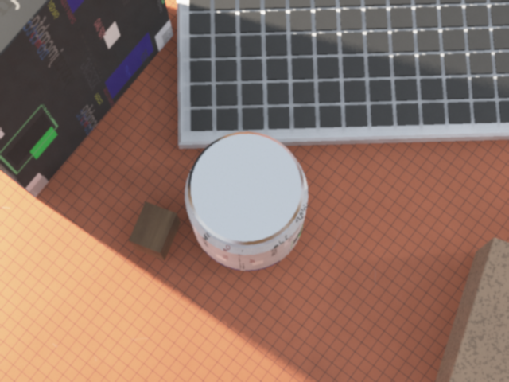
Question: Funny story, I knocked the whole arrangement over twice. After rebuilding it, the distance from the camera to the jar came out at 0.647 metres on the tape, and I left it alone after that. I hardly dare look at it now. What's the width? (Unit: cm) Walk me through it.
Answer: Distance from the camera ≈ 64.7 cm (from the question)
Opposite edges: (185, 201), (307, 201)
Apparent size = 307 − 185 = 122 px
Focal length ≈ 980 px
True size = distance from the camera × apparent size / focal length = 64.7 × 122 / 980 = 8.1 cm
